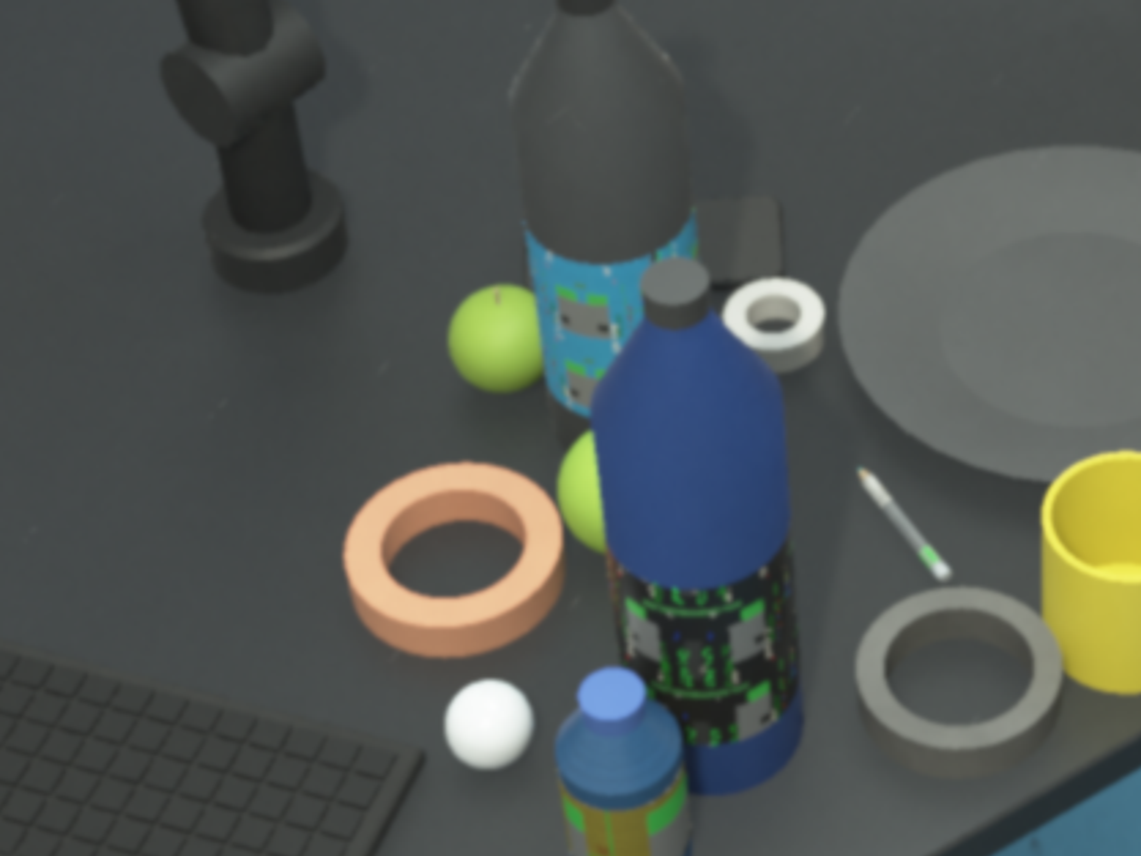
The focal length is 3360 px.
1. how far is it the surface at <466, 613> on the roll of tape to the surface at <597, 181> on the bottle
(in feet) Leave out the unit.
0.8
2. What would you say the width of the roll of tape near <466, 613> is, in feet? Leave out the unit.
0.4
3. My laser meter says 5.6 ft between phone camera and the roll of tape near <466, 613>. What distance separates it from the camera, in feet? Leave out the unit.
5.6
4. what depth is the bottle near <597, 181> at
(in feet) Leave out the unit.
5.5
